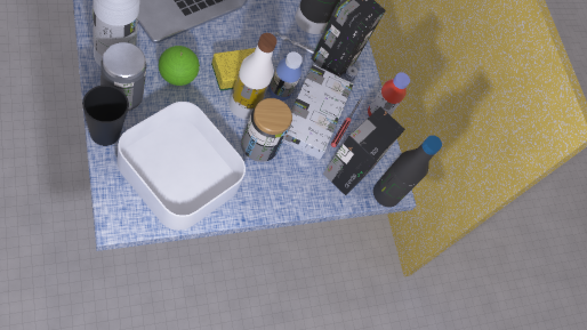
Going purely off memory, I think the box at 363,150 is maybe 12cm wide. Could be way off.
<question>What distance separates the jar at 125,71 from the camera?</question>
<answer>119.9cm</answer>
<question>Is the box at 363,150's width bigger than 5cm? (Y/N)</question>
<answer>Y</answer>
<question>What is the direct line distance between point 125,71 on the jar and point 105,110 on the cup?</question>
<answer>9.7cm</answer>
